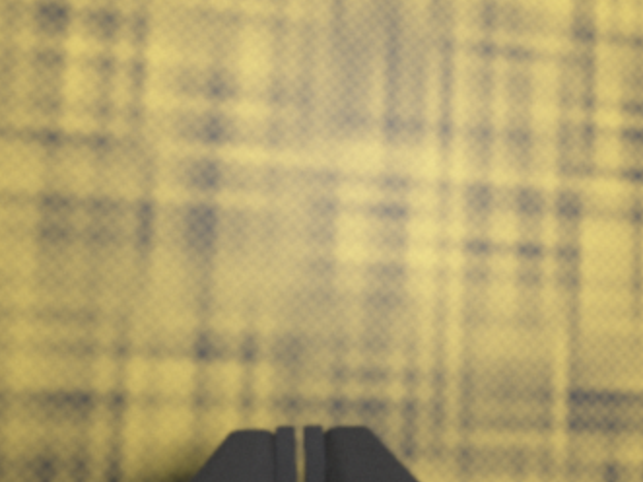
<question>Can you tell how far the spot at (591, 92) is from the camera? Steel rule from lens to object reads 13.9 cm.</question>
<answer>13.9 cm</answer>
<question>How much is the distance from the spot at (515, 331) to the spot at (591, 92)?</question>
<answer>4.1 cm</answer>
